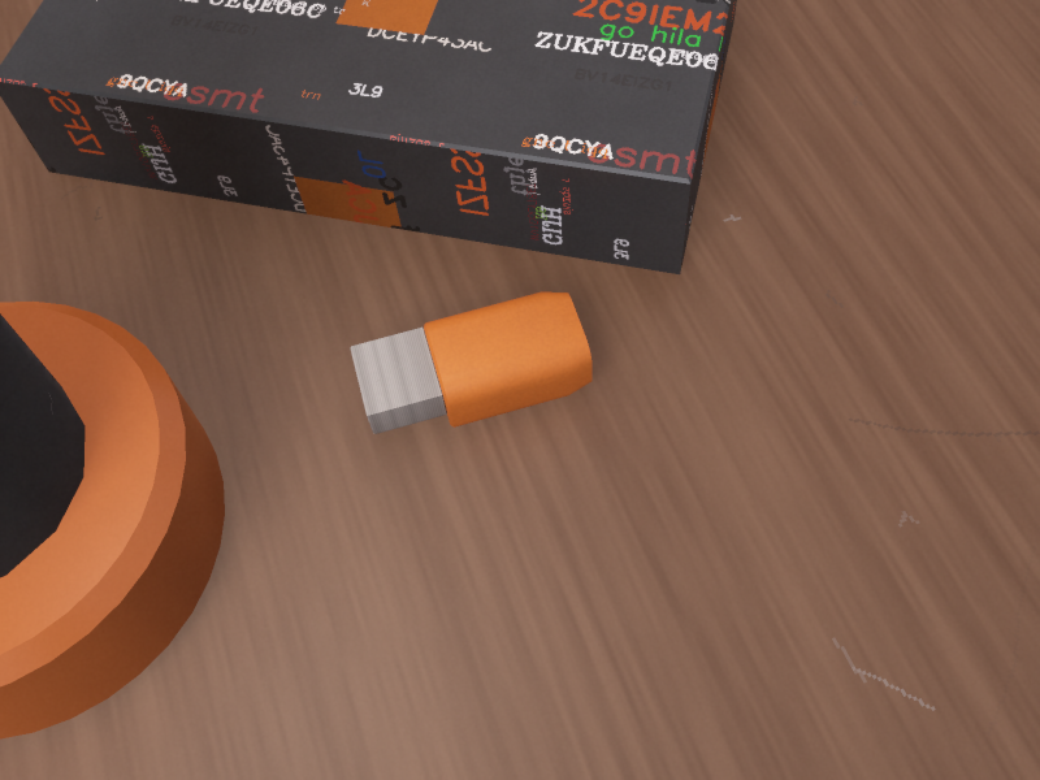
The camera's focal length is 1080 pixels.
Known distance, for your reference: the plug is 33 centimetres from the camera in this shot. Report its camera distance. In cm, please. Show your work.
Depth ≈ 33.0 cm (given)
Answer: 33.0 cm
